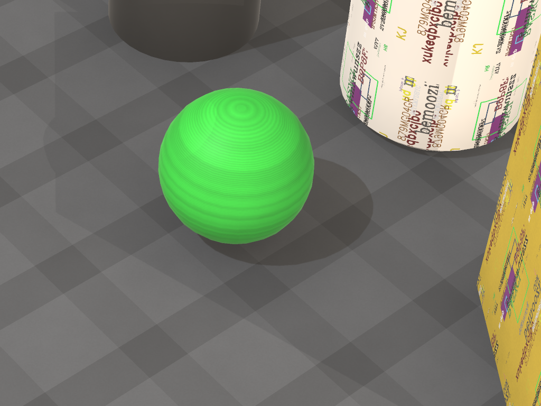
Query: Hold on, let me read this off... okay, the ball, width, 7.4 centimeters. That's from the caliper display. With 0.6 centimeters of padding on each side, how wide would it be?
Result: That would be 8.6 centimeters.
